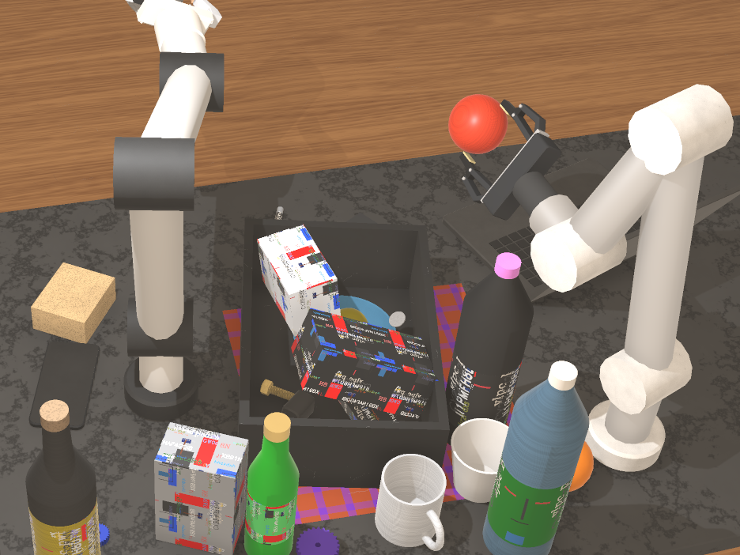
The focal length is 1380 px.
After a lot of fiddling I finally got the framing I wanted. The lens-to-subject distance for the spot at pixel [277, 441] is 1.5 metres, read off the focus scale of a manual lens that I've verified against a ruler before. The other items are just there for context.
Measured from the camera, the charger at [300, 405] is 1.8 metres away.
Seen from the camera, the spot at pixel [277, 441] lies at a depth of 1.5 metres.
